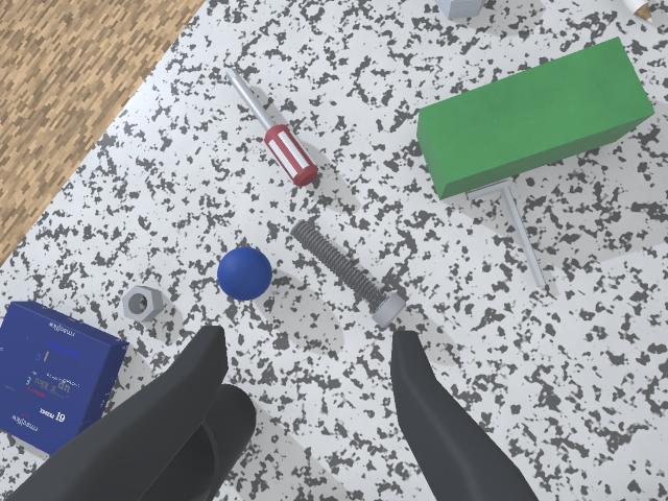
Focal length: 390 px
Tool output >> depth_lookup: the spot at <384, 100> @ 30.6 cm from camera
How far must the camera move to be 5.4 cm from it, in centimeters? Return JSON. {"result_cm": 25.2}
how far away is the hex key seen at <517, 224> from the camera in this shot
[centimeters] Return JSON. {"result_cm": 27.3}
